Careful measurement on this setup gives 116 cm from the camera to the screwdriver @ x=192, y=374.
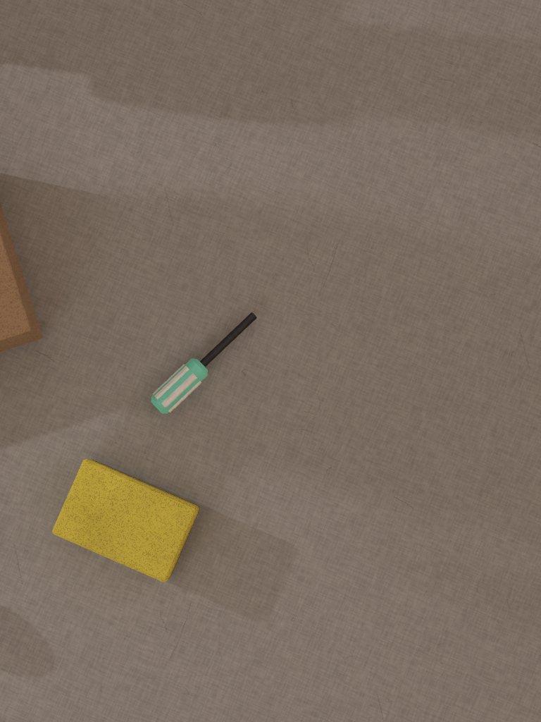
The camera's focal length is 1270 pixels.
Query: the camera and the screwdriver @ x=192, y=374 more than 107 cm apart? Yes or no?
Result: yes
